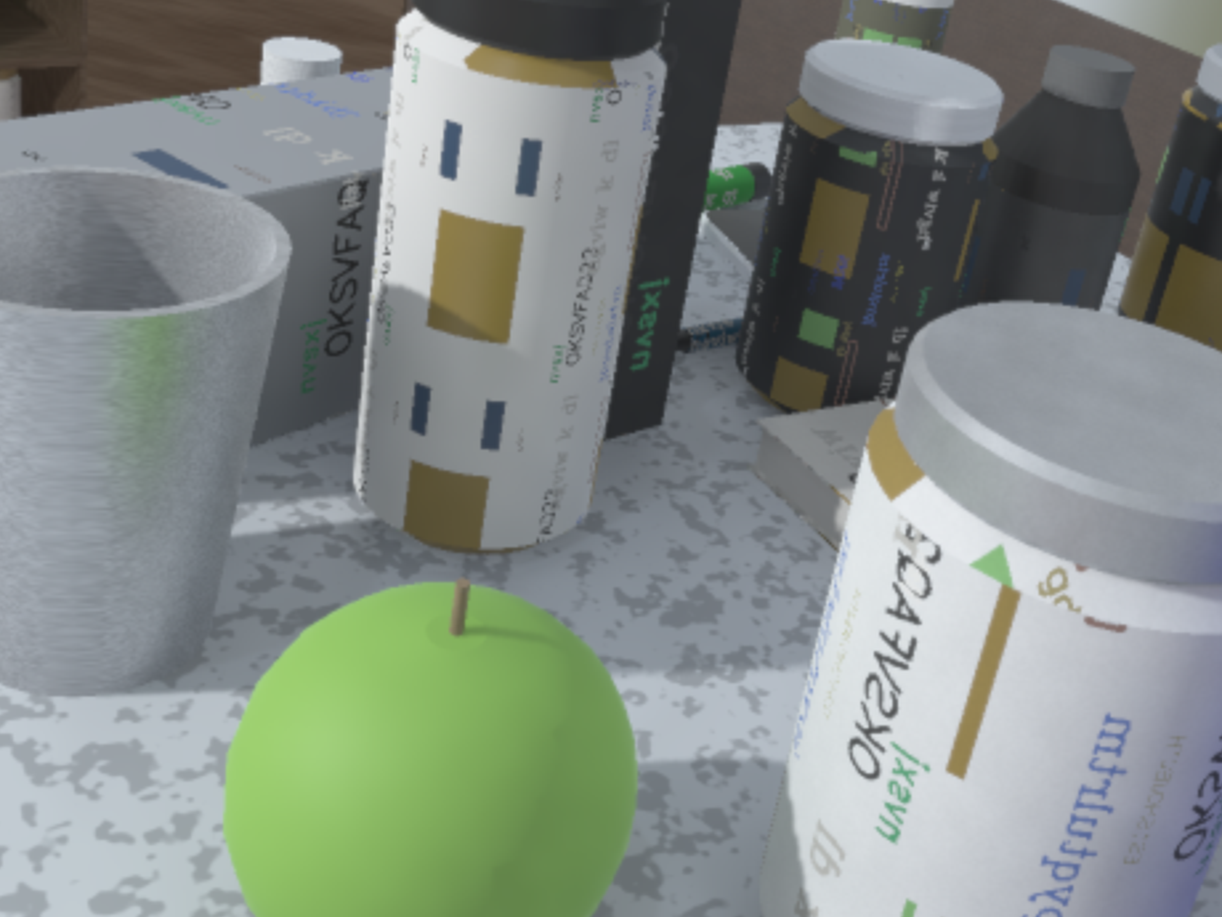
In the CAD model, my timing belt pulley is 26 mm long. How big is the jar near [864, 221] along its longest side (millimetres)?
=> 116 mm
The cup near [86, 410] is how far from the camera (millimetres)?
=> 292 mm
